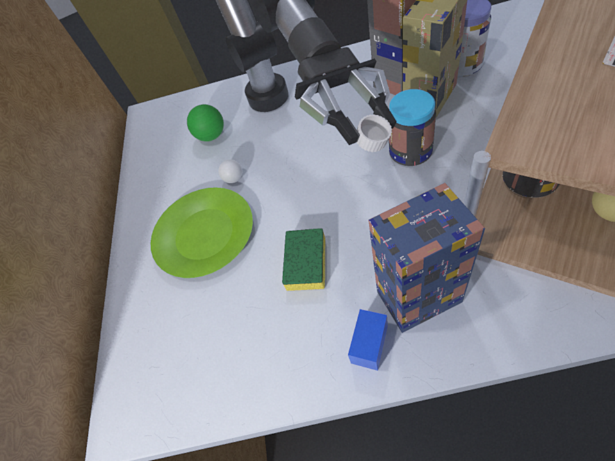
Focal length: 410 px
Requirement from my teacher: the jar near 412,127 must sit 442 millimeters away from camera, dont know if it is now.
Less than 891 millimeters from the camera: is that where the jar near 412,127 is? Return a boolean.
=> True
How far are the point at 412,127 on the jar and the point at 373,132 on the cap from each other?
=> 133 millimeters
